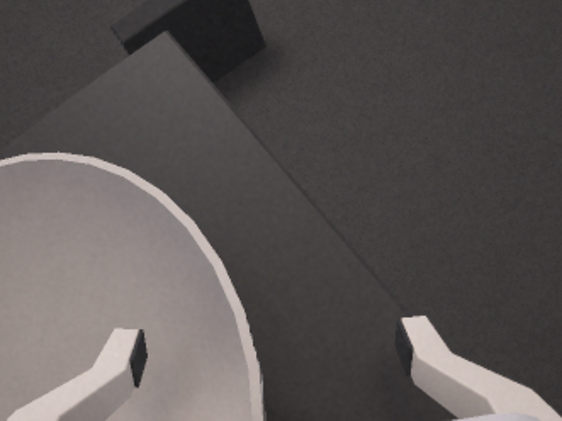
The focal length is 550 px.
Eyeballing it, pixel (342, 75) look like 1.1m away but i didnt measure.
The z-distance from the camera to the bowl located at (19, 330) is 0.24m.
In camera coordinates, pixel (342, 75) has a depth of 1.35m.
